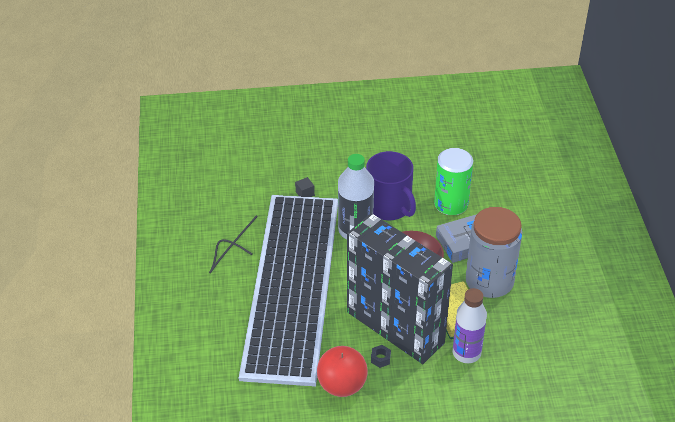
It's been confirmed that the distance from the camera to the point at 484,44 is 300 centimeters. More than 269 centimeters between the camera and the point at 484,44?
yes
